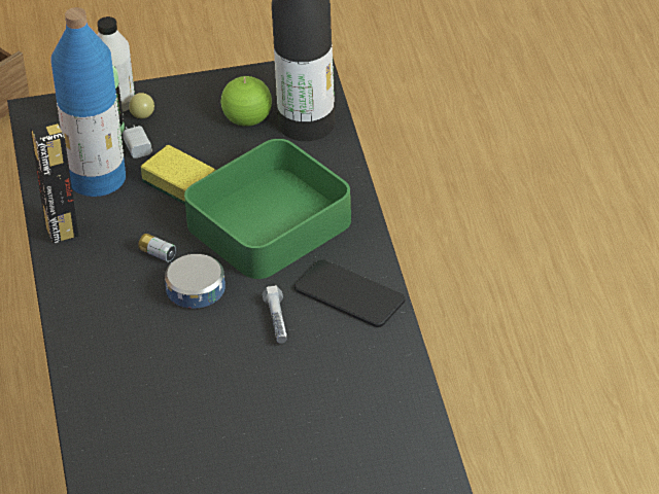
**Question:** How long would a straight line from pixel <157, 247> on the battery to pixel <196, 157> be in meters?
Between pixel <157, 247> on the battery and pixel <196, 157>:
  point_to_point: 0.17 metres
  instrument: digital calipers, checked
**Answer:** 0.17 metres.

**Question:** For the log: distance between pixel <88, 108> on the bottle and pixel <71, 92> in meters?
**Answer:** 0.03 metres.

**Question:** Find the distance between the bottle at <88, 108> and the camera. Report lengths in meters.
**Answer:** 2.54 metres.

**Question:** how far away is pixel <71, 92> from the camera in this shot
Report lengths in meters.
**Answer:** 2.52 metres.

